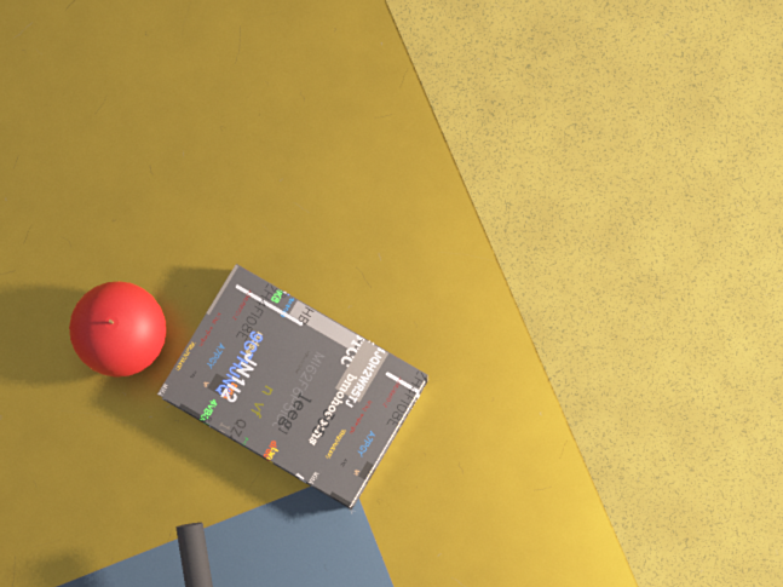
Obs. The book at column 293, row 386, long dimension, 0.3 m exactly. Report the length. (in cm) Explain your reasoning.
Real size ≈ 30.0 cm (as stated)
No estimate is needed, so the answer is 30.0 cm.
